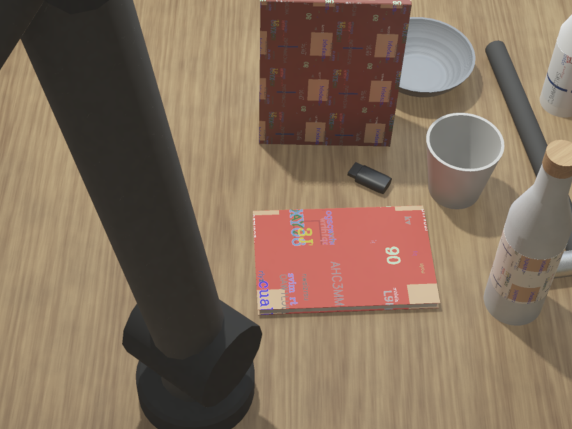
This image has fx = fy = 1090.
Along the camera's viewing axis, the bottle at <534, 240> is 99 centimetres out.
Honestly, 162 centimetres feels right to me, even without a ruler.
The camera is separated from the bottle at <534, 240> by 99 centimetres.
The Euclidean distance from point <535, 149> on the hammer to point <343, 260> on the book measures 26 centimetres.
